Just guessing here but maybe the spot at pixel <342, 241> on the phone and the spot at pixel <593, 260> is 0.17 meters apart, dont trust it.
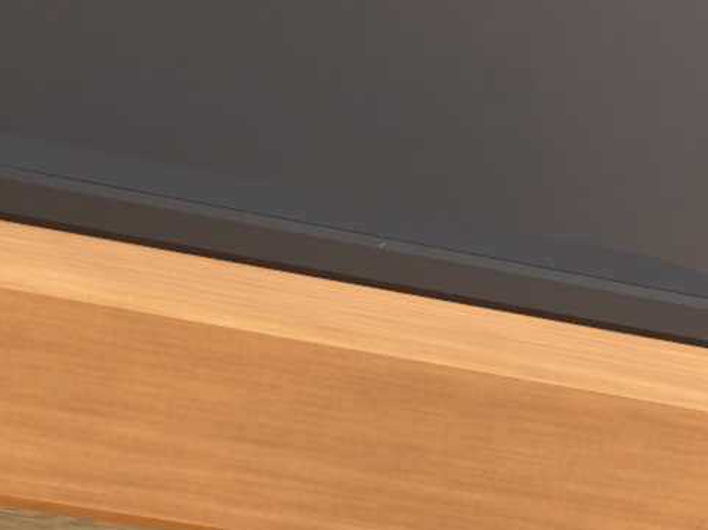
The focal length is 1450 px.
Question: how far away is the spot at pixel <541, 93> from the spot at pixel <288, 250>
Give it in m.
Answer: ~0.114 meters

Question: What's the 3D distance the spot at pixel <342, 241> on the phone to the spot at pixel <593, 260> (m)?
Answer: ~0.063 meters

